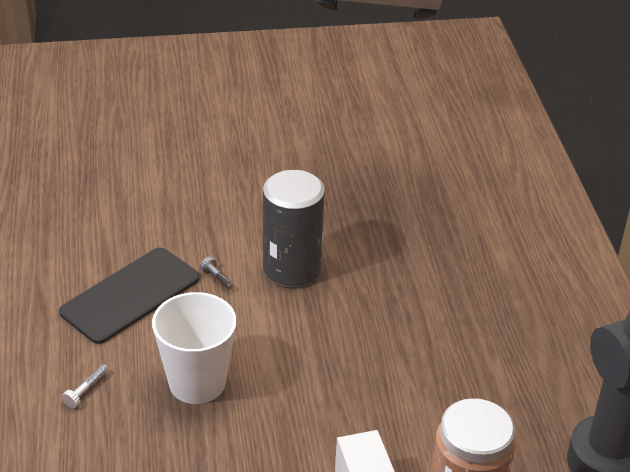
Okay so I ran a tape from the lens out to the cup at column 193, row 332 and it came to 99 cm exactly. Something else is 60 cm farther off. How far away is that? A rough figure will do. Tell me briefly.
That would be 159 cm.
